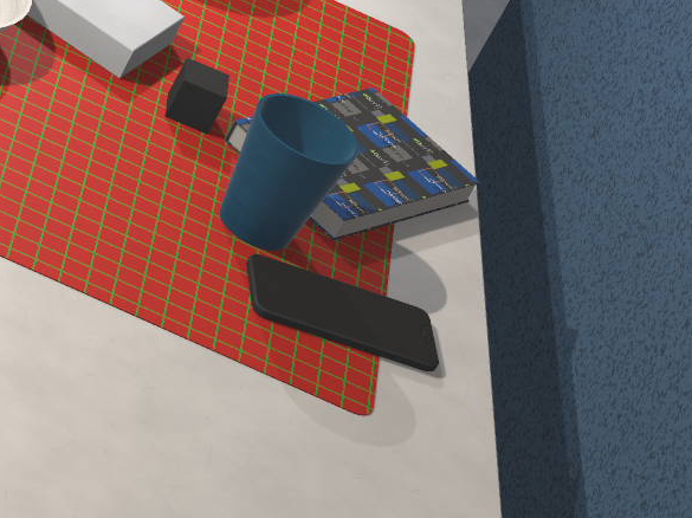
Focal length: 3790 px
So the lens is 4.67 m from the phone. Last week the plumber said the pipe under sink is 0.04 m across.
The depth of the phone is 4.67 m.
